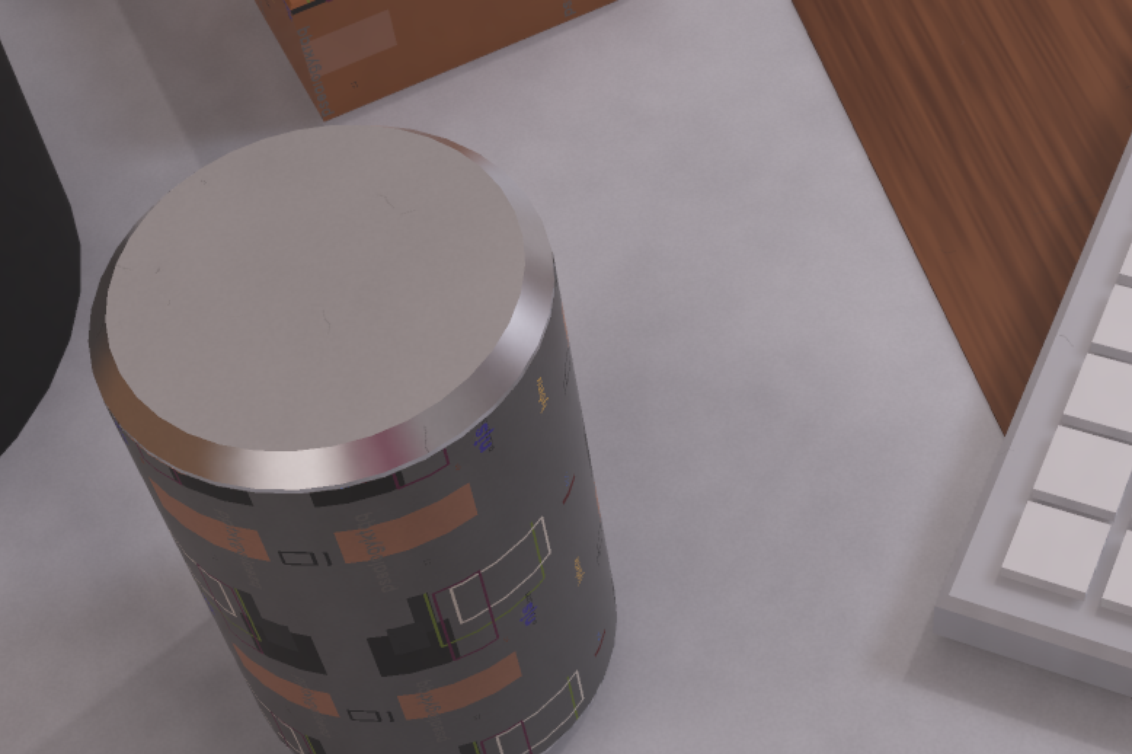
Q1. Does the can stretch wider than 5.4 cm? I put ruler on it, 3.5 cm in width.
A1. no

